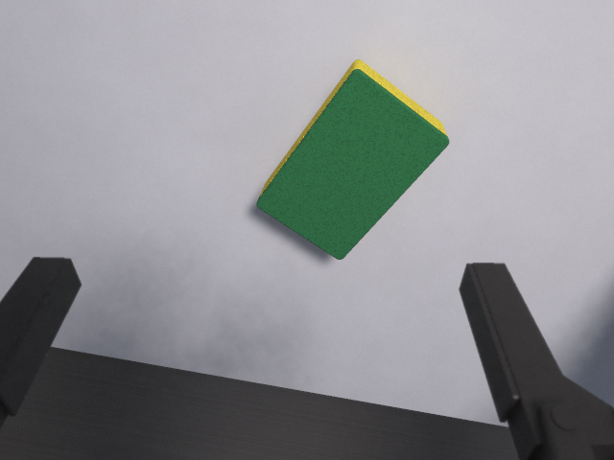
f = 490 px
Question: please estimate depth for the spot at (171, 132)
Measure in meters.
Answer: 0.354 metres

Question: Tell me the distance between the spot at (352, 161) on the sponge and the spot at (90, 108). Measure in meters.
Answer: 0.194 metres

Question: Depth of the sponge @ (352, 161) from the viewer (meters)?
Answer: 0.313 metres

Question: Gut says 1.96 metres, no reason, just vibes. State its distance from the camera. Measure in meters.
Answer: 0.313 metres

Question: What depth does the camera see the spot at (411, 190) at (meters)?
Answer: 0.356 metres

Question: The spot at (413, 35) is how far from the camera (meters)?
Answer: 0.303 metres

